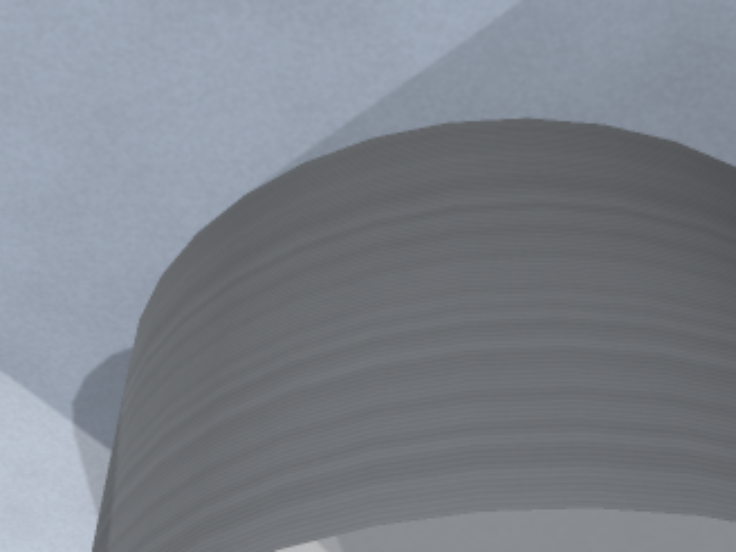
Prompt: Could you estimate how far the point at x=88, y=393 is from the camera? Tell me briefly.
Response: The point at x=88, y=393 is at a depth of 15.2cm.

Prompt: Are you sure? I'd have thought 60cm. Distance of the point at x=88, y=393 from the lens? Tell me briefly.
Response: The distance between the lens and the point at x=88, y=393 is 15.2cm.

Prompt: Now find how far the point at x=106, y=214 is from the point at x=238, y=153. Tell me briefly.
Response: Measured in 3D, the distance from the point at x=238, y=153 to the point at x=106, y=214 is 1.8cm.

